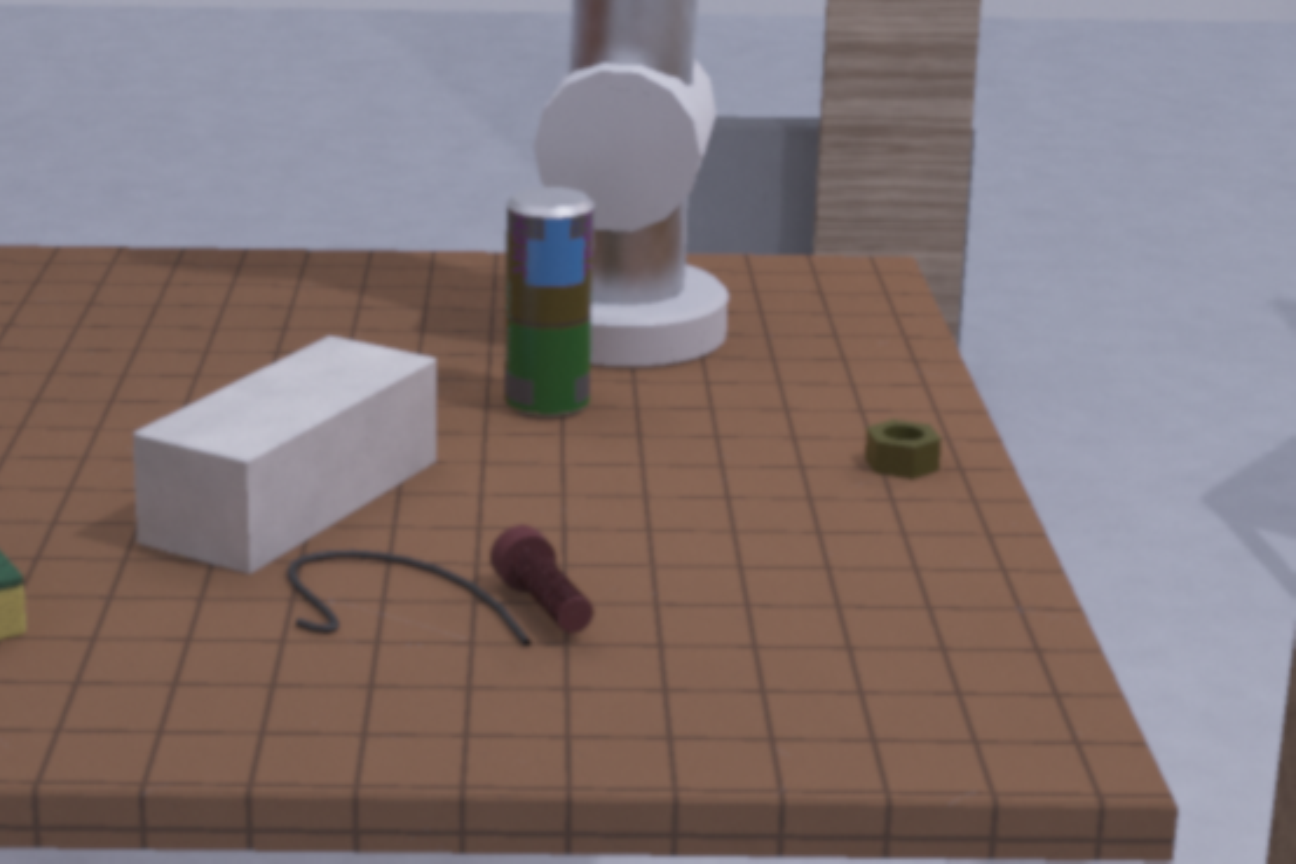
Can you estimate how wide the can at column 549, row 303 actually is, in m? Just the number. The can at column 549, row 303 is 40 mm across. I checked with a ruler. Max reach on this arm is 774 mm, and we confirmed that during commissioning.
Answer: 0.04
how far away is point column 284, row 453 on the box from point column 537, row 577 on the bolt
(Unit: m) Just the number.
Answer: 0.12
